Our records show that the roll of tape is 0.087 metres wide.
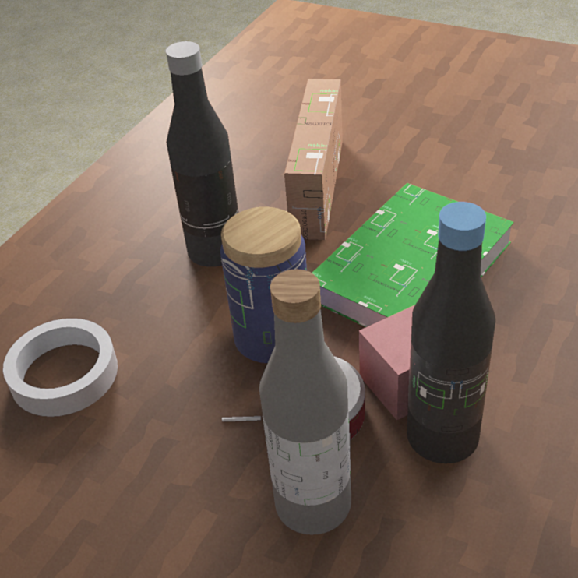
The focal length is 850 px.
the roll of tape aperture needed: 0.087 metres
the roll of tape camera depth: 0.667 metres
